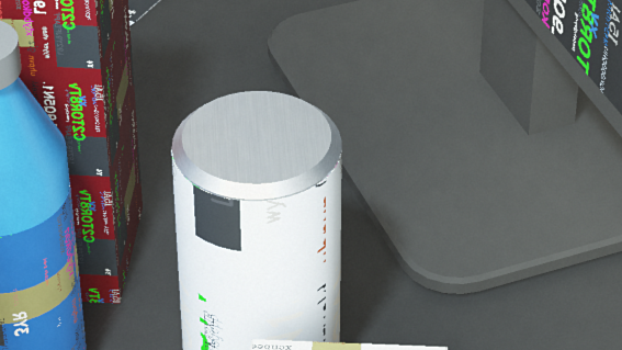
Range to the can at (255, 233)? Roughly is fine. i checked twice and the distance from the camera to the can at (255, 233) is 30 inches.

30 inches

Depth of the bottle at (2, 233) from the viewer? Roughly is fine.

30 inches

